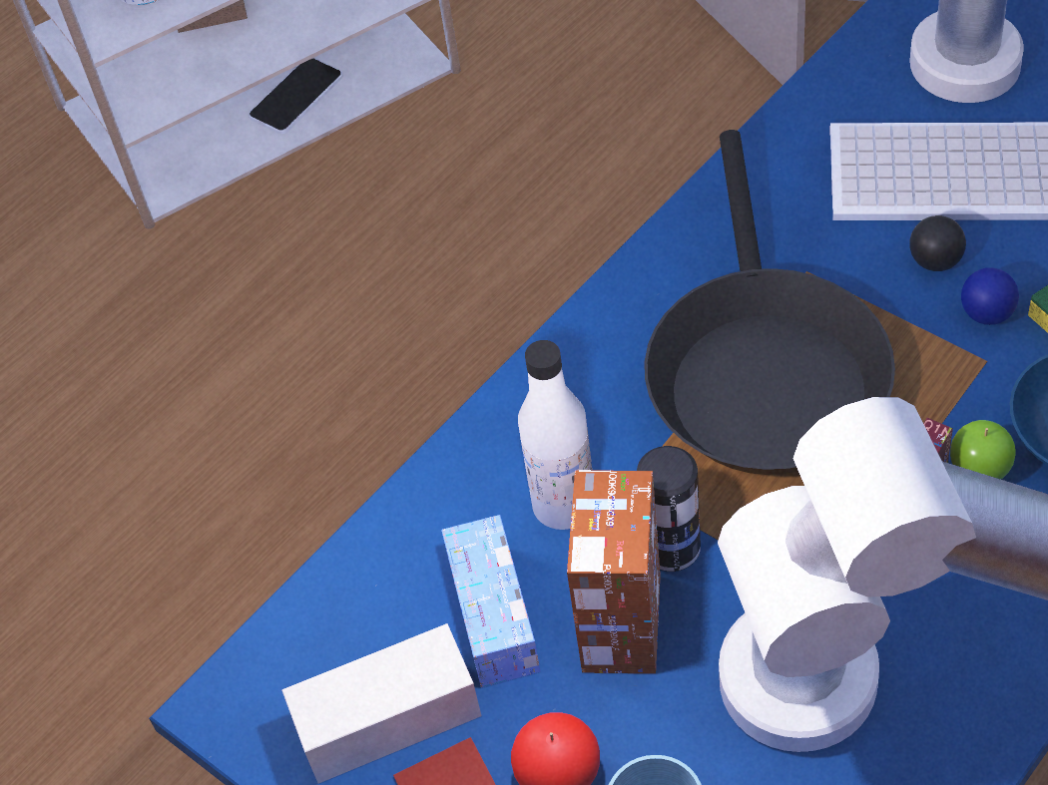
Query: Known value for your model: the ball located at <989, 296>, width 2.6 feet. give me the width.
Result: 2.6 feet can't be right. It looks like about 0.2 feet.
